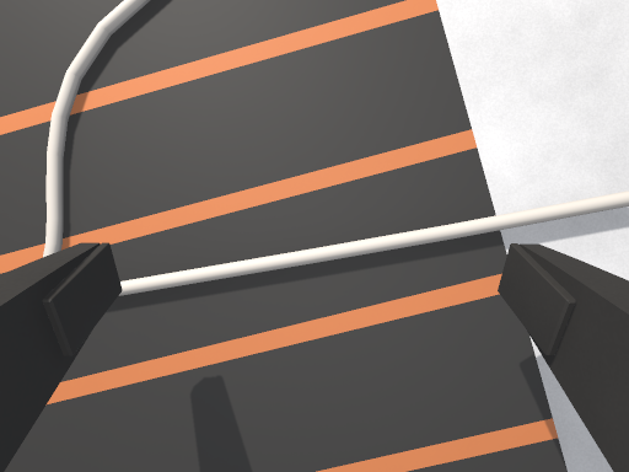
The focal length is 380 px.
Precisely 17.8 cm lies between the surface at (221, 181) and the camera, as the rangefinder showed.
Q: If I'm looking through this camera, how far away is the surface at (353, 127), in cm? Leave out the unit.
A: 17.5
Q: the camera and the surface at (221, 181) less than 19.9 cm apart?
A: Yes.
